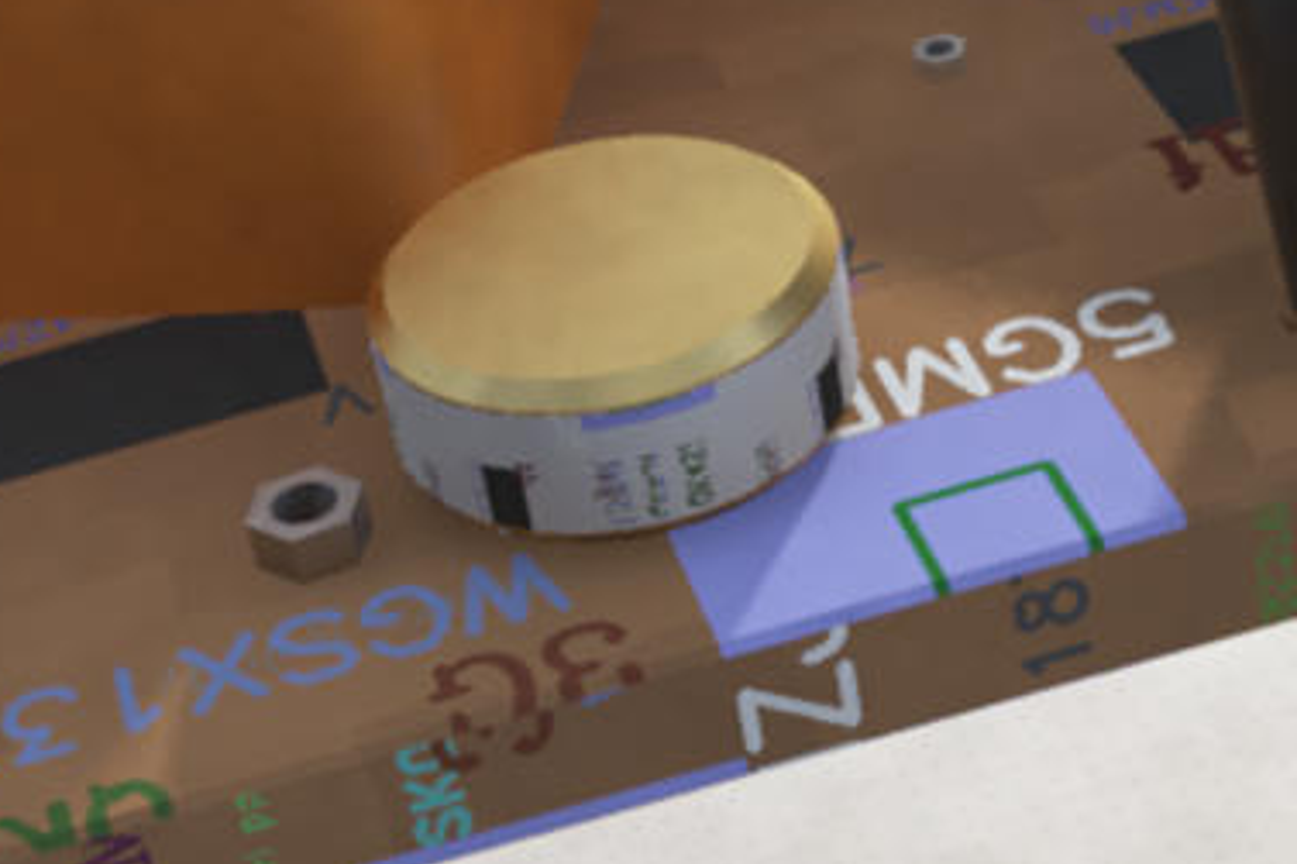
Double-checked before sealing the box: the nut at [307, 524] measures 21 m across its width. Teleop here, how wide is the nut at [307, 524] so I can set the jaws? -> It looks closer to 21 millimetres, so I'd double-check that 21 m.
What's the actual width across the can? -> Probably around 83 millimetres.
